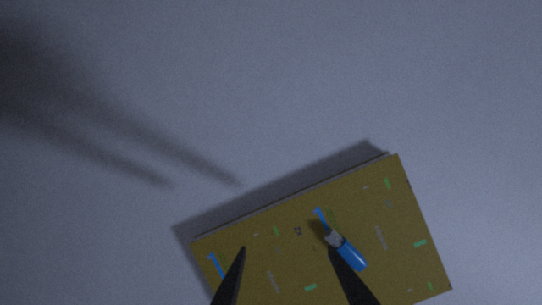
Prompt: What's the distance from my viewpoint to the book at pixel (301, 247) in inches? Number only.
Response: 8.2

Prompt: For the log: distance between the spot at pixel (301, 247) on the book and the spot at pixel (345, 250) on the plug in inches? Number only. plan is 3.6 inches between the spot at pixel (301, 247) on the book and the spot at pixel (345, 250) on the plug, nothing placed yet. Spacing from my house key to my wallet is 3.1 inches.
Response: 1.7

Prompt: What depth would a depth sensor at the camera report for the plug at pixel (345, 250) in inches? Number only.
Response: 7.6

